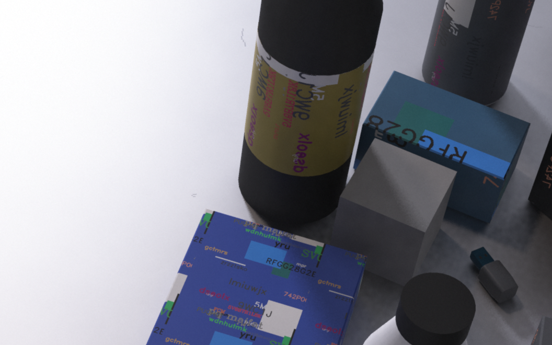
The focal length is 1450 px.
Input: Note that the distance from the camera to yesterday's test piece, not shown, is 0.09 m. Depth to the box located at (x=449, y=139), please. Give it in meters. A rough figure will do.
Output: Roughly 0.8 m.
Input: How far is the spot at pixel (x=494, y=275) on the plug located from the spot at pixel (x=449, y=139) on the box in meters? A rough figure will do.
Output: Roughly 0.08 m.
